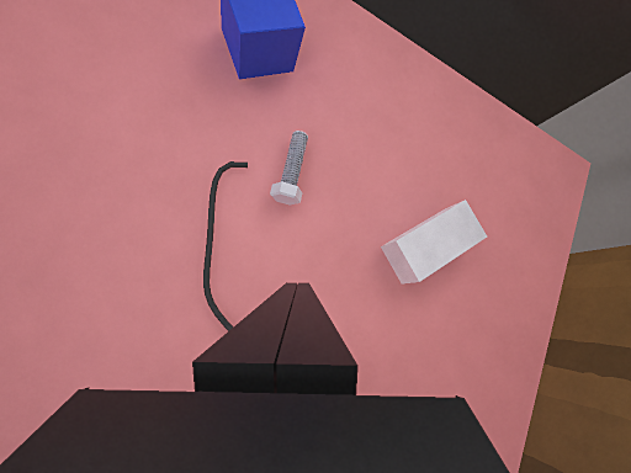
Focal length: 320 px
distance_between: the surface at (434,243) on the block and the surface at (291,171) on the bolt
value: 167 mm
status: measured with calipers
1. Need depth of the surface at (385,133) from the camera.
About 390 mm
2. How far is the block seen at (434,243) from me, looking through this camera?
About 335 mm
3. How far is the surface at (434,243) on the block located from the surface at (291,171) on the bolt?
167 mm
